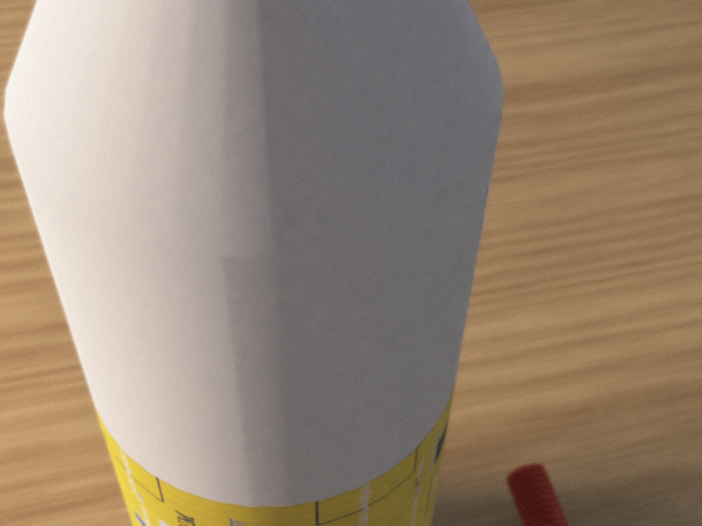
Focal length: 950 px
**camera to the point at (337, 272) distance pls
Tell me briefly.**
Estimated at 0.148 m.

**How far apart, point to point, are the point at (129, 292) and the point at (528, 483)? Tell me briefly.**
~0.233 m

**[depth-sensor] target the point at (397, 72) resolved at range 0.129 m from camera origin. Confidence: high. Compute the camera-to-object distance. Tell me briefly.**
0.129 m from the camera.

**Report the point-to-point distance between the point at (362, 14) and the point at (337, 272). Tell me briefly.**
0.036 m

